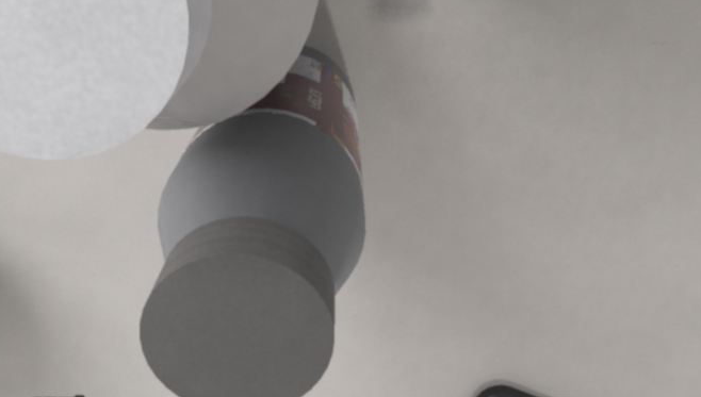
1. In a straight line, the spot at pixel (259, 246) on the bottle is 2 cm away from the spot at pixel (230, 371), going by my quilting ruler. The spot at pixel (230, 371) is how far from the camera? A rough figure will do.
Roughly 10 cm.
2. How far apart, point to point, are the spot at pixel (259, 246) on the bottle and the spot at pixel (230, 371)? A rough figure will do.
2 cm.
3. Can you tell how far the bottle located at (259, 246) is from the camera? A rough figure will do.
Roughly 10 cm.
